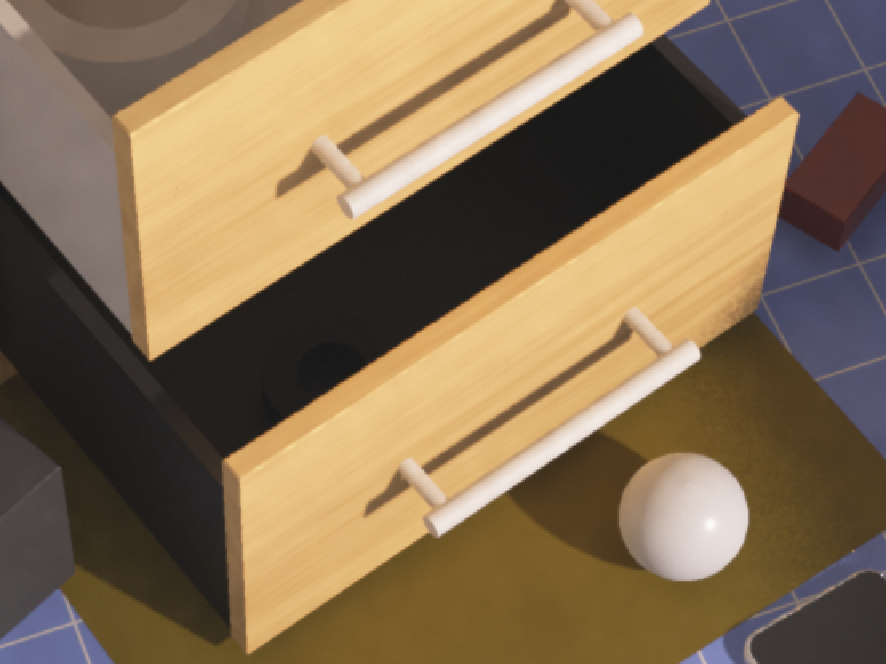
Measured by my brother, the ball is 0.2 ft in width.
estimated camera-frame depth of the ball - 5.2 ft.
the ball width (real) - 0.2 ft.
